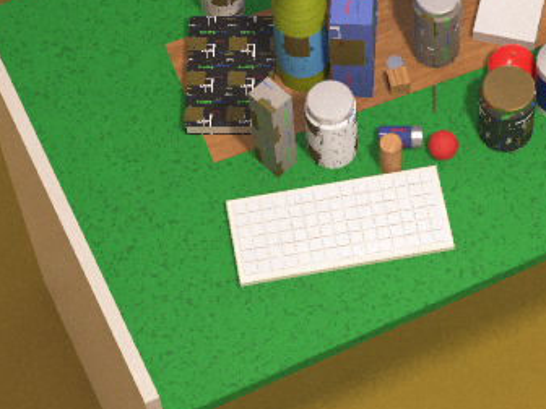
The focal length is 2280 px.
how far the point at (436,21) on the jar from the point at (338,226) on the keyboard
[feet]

1 ft

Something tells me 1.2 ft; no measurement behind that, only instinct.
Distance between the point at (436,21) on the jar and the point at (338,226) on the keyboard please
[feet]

1 ft

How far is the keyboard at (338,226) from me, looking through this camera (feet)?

10.4 ft

